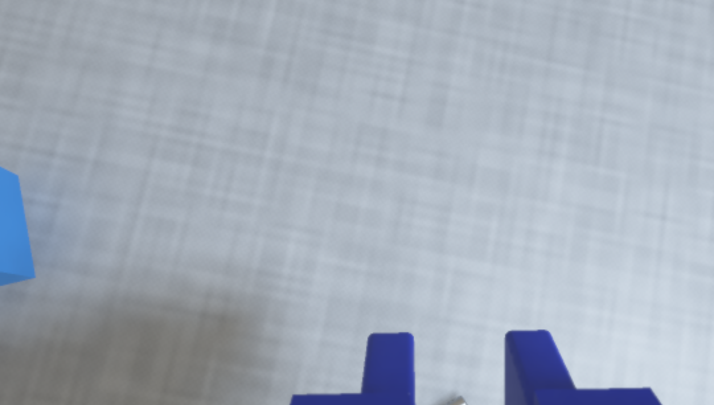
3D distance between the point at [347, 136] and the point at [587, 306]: 0.111 m
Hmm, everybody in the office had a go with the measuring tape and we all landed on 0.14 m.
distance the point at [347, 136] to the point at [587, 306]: 0.14 m
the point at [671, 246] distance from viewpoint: 0.358 m
